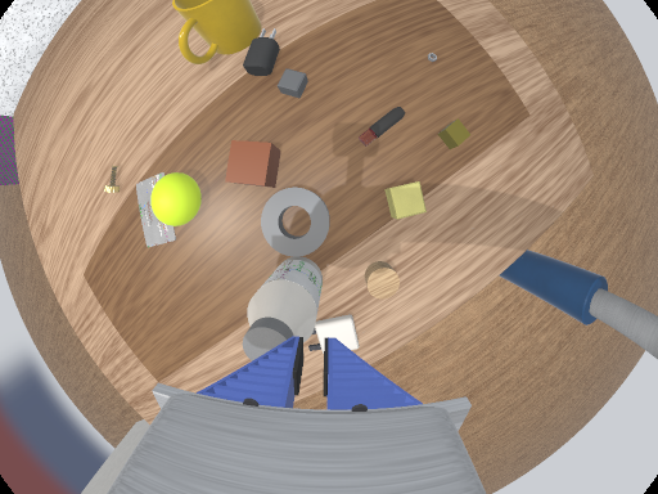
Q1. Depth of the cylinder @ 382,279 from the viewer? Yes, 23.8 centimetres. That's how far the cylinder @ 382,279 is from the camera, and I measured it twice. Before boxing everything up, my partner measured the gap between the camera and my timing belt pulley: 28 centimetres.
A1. 23.8 centimetres

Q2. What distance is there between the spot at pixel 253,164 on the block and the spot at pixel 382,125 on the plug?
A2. 12.9 centimetres

